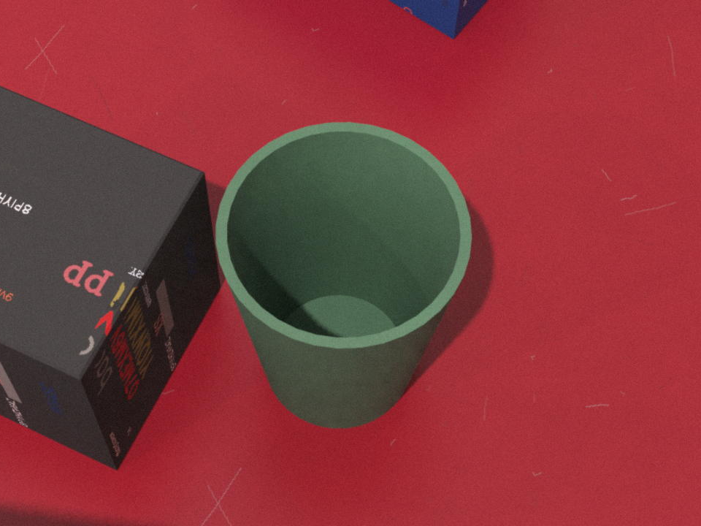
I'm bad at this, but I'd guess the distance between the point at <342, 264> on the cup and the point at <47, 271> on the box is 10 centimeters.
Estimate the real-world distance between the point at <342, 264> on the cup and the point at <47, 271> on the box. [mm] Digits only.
102

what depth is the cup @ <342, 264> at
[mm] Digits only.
434

